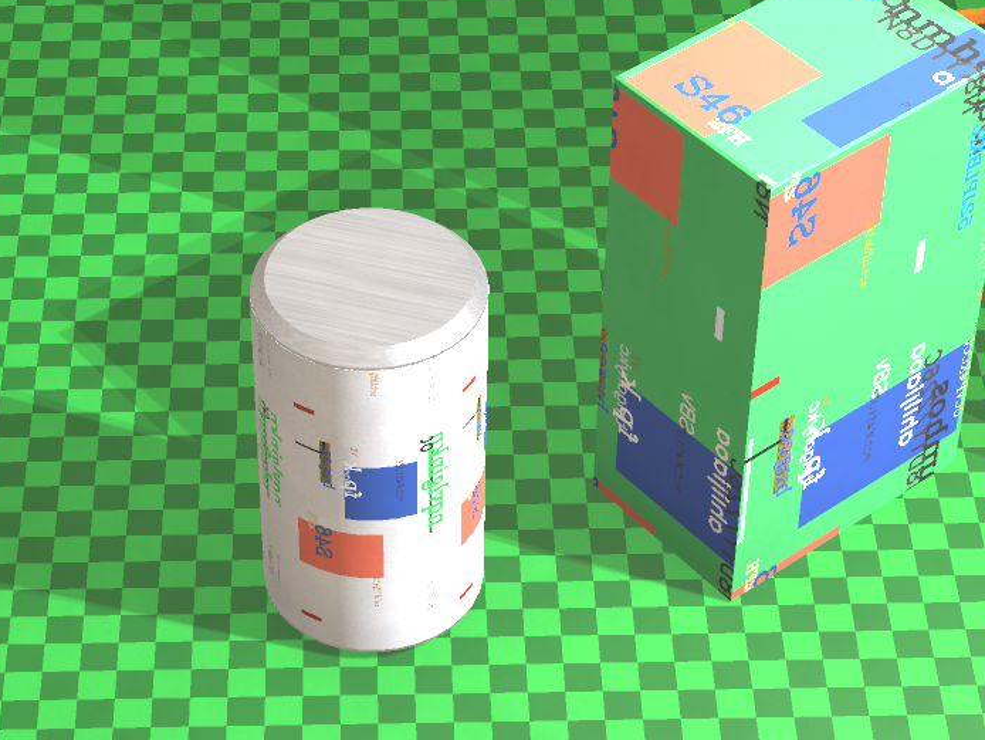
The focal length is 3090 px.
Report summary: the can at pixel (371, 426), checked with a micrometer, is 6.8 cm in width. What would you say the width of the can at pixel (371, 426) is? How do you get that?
Physical size: about 6.8 cm, as given
So the width is 6.8 cm.
